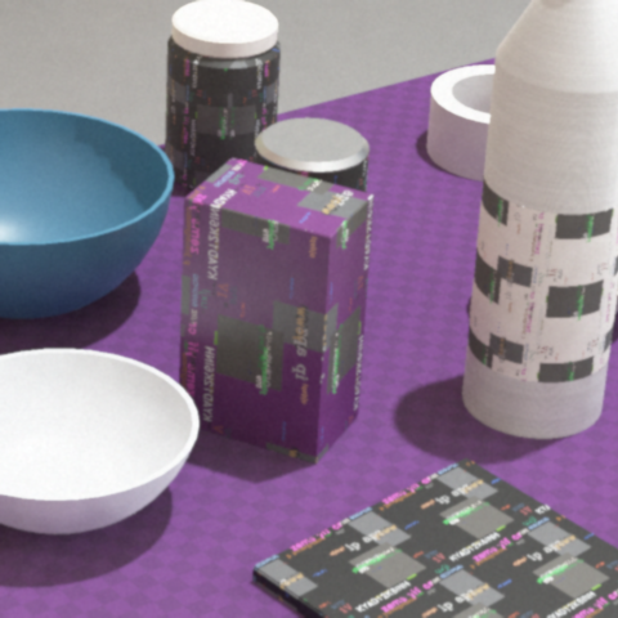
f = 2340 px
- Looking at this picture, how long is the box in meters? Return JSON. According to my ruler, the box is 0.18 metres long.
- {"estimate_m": 0.18}
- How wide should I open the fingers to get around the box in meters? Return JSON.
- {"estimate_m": 0.12}
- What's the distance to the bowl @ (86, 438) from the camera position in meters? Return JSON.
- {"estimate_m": 1.5}
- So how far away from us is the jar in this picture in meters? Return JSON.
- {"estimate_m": 1.77}
